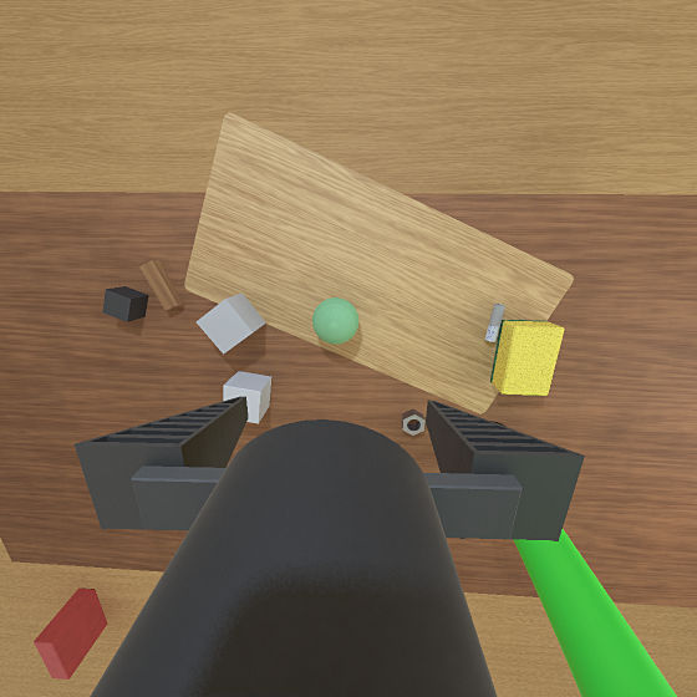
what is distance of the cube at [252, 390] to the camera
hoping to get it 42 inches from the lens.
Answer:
about 16 inches
